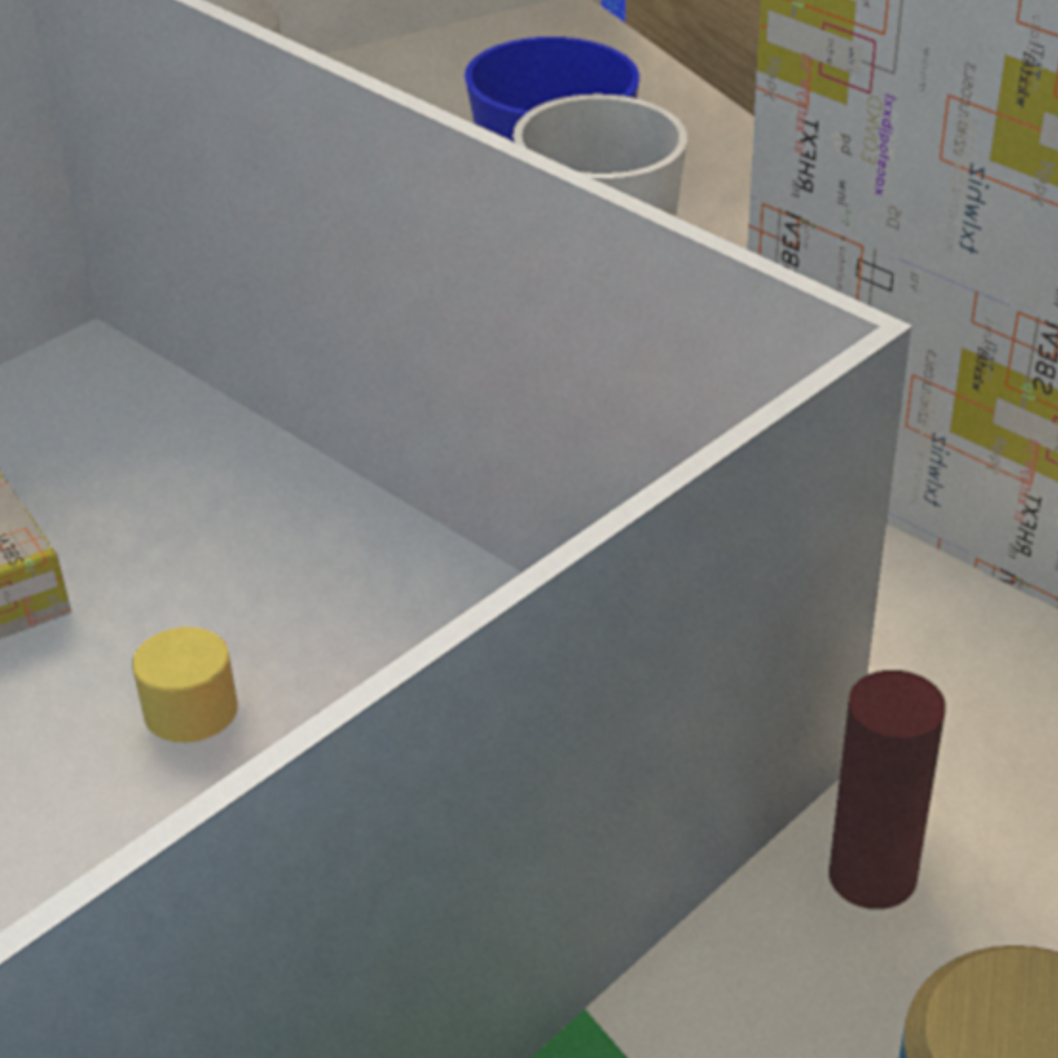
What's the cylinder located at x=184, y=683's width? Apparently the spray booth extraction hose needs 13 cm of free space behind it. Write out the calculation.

Distance ≈ 61.6 cm
Endpoints: (139, 693), (233, 675)
Apparent span = √((233 − 139)² + (693 − 675)²) = 96 px
Focal length ≈ 1920 px
Physical span = distance × apparent span ÷ focal length = 61.6 × 96 ÷ 1920 = 3.1 cm
